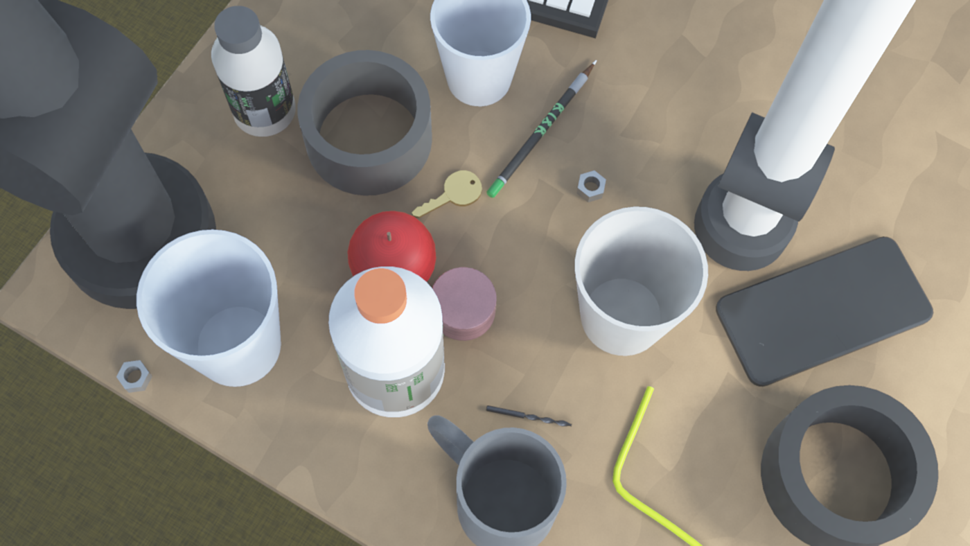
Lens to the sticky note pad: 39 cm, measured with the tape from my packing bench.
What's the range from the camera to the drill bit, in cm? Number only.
79.9

